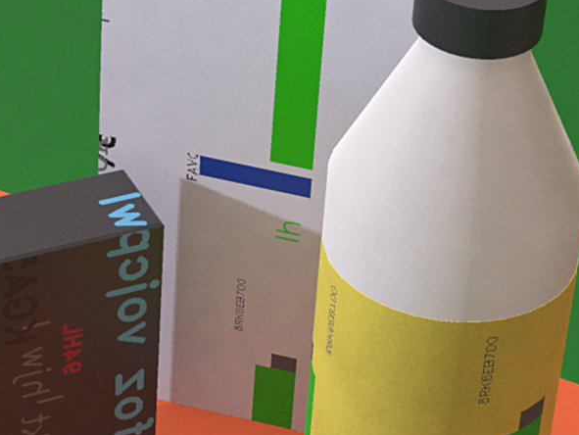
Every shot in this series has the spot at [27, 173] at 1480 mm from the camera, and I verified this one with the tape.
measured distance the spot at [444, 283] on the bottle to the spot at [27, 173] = 868 mm.
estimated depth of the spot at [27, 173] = 1480 mm.
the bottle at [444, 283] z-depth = 634 mm.
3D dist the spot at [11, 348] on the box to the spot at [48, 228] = 36 mm.
